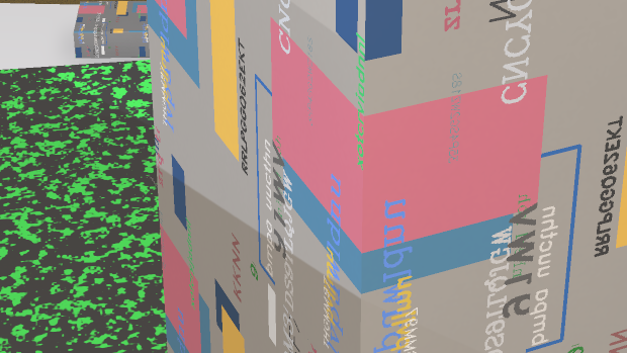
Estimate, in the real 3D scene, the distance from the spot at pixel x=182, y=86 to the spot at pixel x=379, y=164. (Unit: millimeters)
About 62 millimeters.
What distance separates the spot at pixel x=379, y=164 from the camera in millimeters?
About 175 millimeters.
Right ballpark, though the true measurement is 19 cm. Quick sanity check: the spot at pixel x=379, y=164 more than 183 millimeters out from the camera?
Yes.
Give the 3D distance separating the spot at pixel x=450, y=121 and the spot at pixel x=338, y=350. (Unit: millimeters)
About 37 millimeters.
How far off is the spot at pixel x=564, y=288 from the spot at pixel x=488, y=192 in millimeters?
About 22 millimeters.
